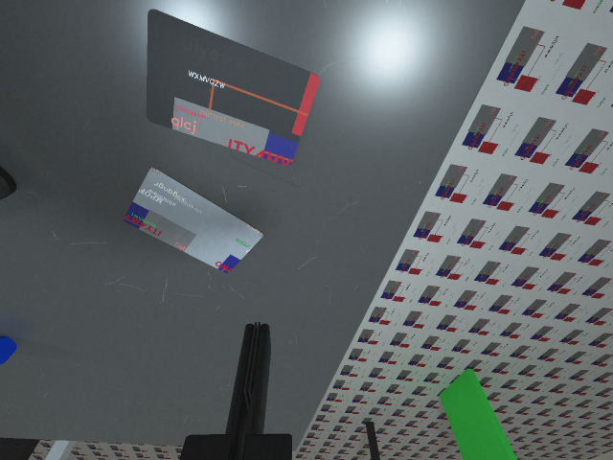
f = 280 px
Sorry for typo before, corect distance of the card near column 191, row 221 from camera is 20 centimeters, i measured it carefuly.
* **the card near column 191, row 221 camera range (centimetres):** 20
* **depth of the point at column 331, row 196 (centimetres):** 19
